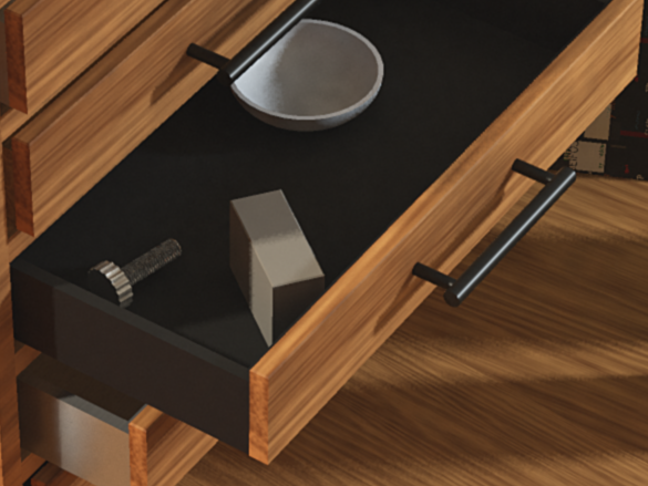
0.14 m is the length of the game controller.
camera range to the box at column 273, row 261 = 1.9 m
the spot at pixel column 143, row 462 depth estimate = 1.9 m
